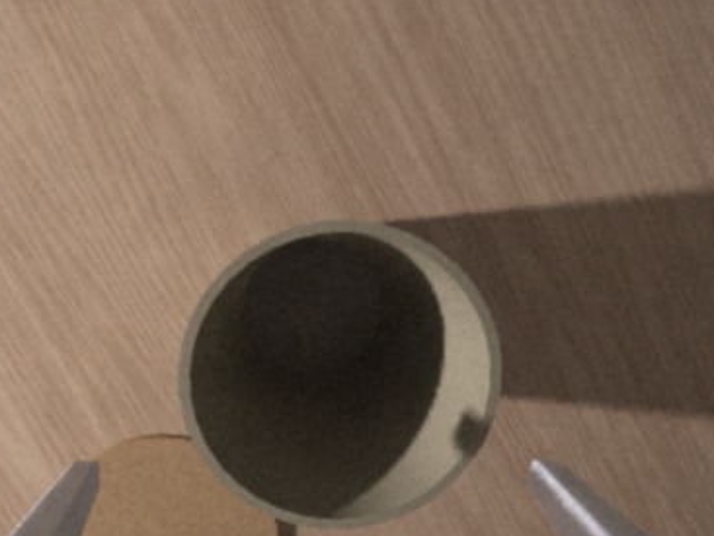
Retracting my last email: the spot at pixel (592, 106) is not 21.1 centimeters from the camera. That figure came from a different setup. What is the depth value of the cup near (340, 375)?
~27 centimeters.

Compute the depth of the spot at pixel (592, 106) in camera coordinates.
~27.6 centimeters.

